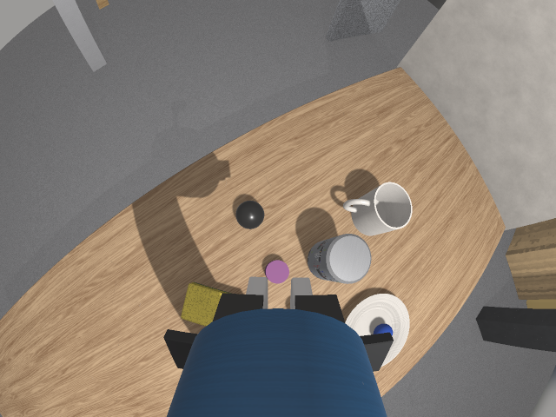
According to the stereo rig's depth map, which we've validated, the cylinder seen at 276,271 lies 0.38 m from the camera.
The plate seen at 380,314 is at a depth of 0.4 m.
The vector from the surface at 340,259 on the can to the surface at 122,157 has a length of 1.19 m.
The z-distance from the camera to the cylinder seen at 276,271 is 0.38 m.
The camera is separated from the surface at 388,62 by 1.48 m.
